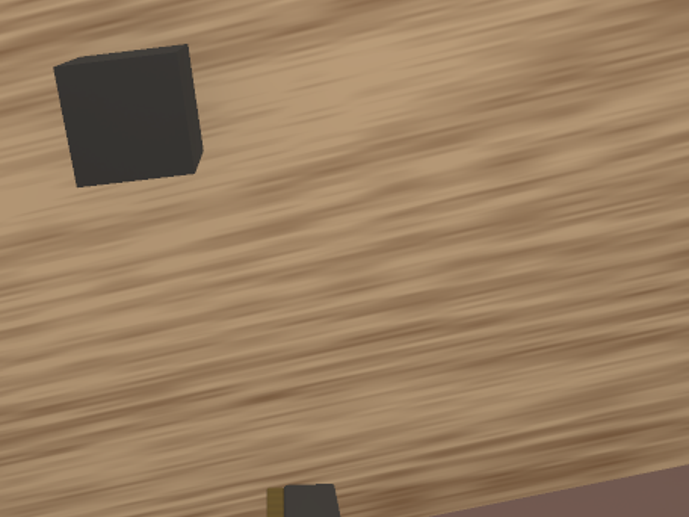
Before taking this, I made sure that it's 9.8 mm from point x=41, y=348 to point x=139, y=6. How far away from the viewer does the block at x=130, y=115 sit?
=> 17.9 cm
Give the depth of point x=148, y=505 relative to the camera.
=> 24.4 cm
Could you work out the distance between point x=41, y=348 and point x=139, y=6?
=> It looks closer to 9.8 cm, so I'd double-check that 9.8 mm.
